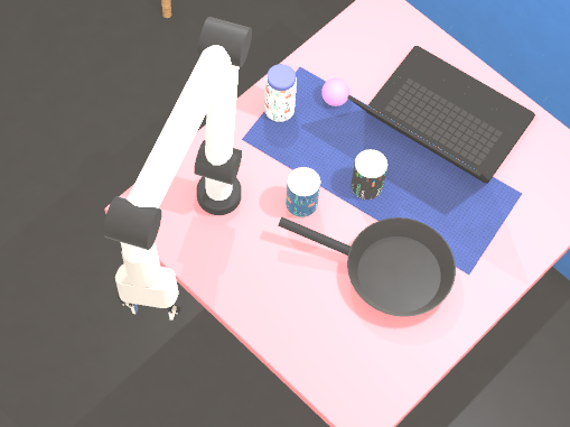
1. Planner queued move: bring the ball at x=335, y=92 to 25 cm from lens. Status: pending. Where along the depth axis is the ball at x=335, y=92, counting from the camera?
282 cm
